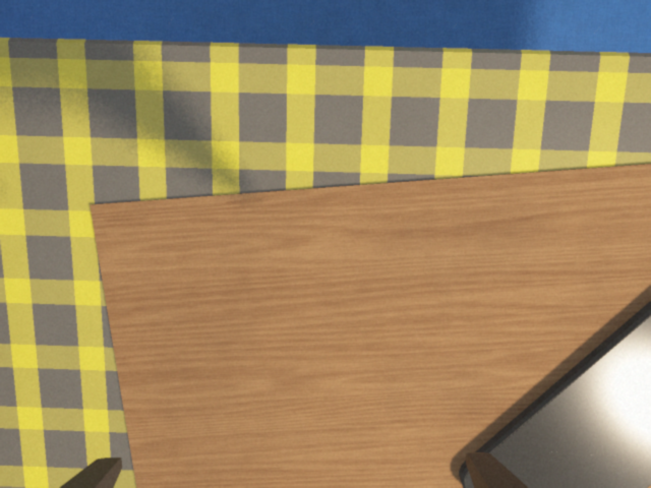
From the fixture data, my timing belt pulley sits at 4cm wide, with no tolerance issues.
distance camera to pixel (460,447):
29cm
